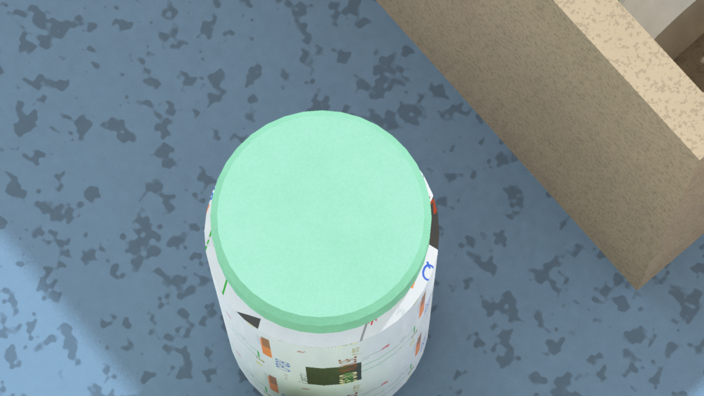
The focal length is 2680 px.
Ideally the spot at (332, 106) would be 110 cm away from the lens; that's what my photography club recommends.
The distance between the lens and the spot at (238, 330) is 77 cm.
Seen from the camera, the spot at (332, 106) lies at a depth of 89 cm.
